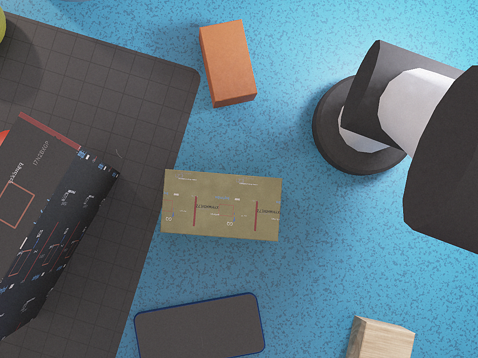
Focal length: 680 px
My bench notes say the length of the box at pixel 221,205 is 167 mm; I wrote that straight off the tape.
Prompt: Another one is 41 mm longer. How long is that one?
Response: That would be 208 mm.

